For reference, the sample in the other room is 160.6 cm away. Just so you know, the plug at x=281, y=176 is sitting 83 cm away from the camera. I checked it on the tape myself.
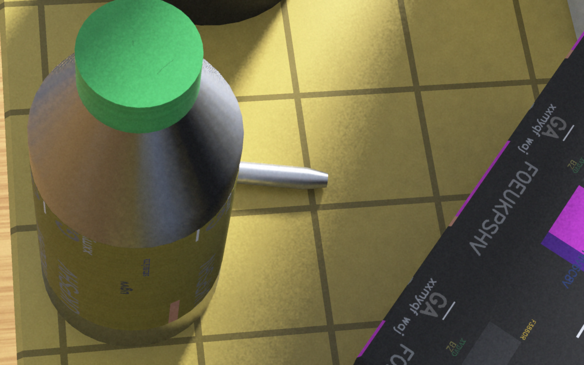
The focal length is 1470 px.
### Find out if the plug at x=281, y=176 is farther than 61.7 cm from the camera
Yes

